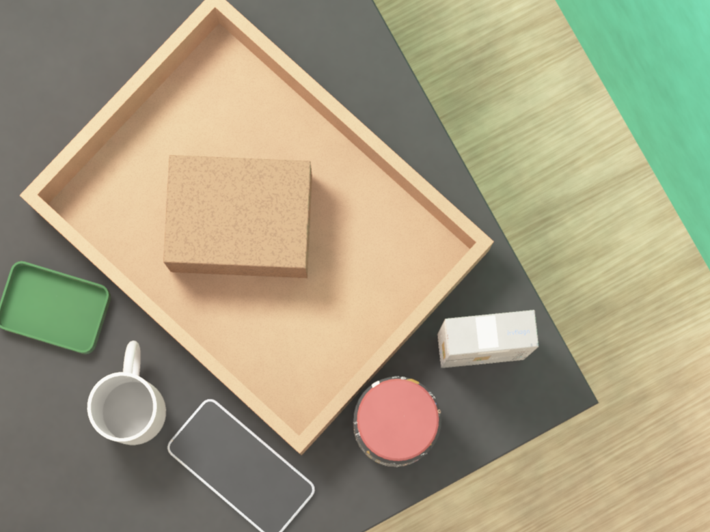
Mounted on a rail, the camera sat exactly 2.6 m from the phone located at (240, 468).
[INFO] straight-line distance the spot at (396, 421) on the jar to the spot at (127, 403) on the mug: 0.38 m.
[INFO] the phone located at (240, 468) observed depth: 2.6 m.
